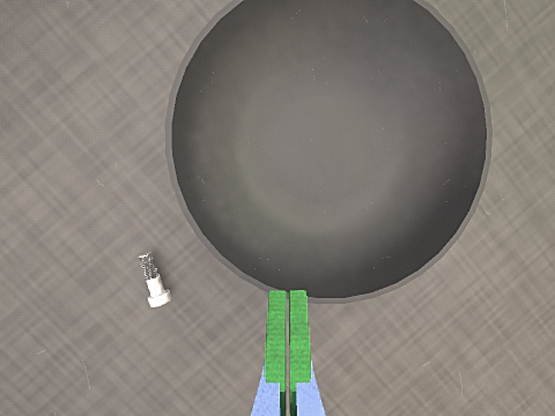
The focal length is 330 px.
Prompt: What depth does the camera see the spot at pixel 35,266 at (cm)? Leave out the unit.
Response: 20

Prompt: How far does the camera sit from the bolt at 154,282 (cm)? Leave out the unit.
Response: 19

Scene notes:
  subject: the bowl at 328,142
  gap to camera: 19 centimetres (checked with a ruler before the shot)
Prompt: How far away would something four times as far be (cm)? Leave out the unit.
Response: 76

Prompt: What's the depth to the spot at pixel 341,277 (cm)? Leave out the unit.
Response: 17

